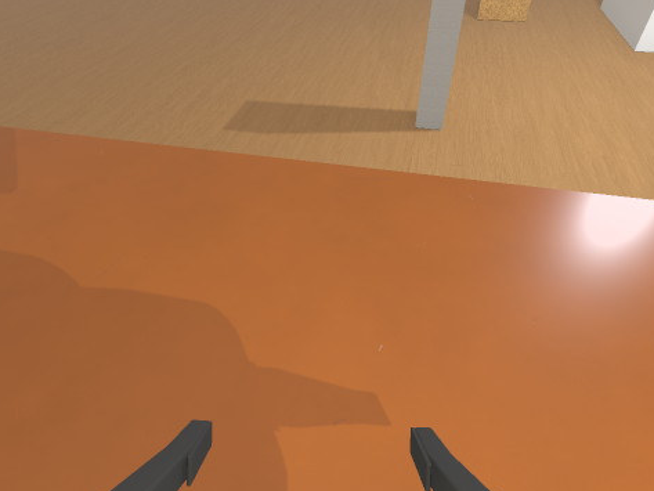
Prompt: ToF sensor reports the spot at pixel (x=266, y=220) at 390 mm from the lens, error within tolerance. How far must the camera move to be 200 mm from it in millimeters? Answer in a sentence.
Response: Going by the figure you gave, it's 190 mm.

